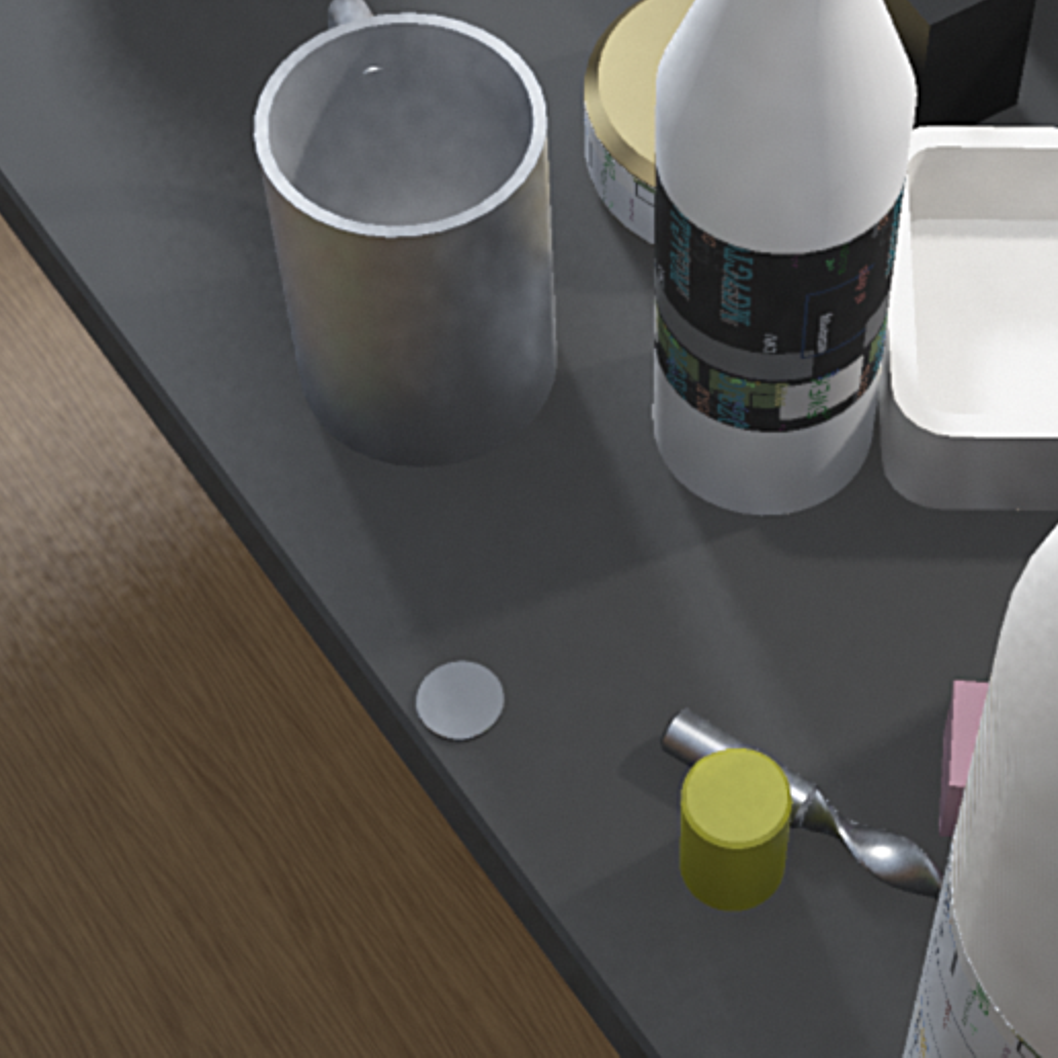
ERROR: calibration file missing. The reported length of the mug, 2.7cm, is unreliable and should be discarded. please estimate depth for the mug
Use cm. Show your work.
True size ≈ 12.1 cm
Endpoints: (395, 14), (415, 465)
Size in pixels = √((415 − 395)² + (465 − 14)²) = 451 px
Focal length ≈ 2680 px
Distance = focal length × true size ÷ size in pixels = 2680 × 12.1 ÷ 451 = 71.9 cm
